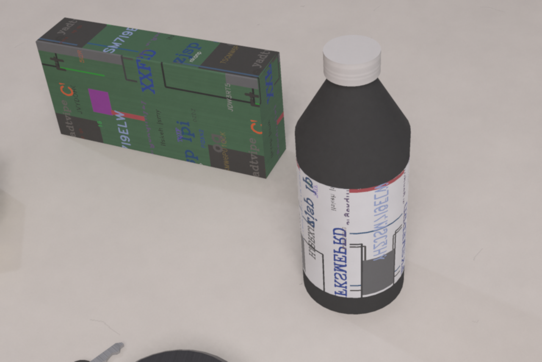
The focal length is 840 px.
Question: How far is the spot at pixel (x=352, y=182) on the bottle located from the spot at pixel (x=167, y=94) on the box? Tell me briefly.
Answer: Straight line: 0.21 m.

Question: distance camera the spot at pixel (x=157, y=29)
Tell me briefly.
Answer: Depth: 0.812 m.

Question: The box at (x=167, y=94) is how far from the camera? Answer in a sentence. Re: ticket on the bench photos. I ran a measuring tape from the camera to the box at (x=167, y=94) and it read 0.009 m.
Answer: It looks closer to 0.609 m, so I'd double-check that 0.009 m.

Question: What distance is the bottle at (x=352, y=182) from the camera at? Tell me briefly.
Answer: Depth: 0.448 m.

